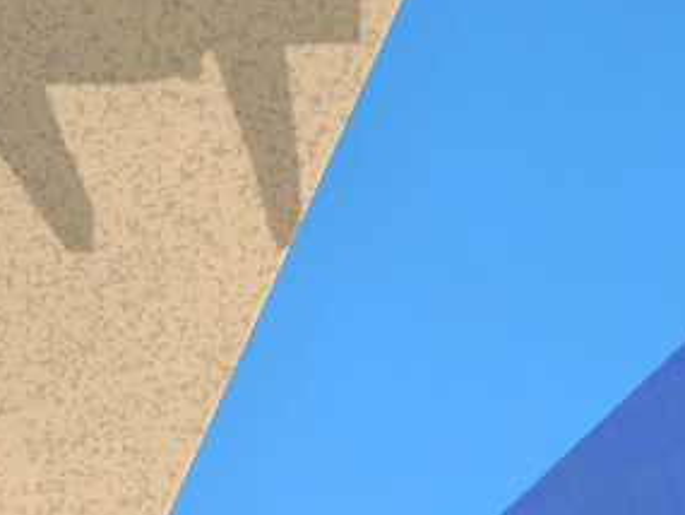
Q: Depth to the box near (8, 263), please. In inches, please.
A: about 9.2 inches
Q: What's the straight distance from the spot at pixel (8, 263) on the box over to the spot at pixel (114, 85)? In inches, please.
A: about 1.7 inches
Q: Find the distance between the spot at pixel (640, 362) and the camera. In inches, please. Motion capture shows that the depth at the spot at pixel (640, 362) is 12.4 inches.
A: 12.4 inches
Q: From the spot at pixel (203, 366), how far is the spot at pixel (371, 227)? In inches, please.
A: about 3 inches
